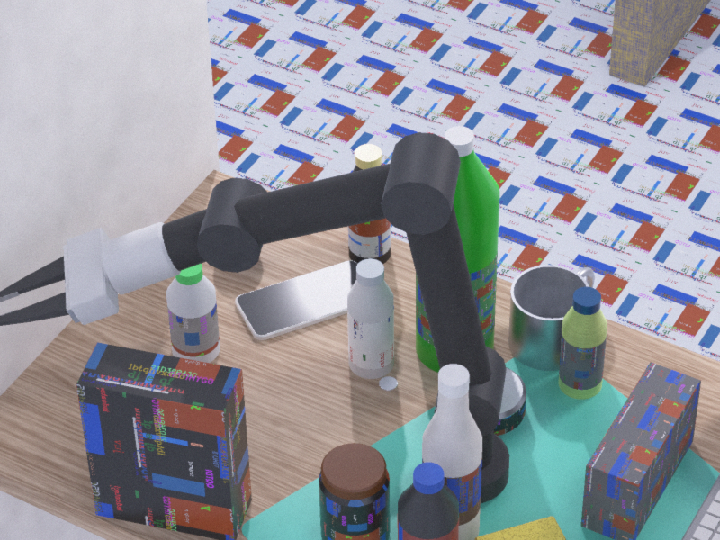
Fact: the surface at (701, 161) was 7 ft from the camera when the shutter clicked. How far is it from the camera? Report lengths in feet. The camera is 7 ft from the surface at (701, 161).
